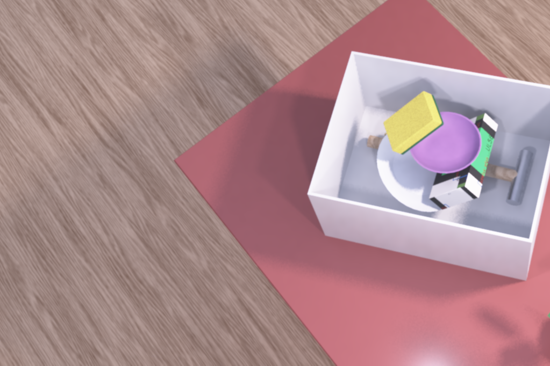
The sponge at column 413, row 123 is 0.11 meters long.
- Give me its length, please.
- 0.11 meters
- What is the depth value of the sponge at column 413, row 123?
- roughly 1.78 meters
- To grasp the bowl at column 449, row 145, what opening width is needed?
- roughly 0.12 meters
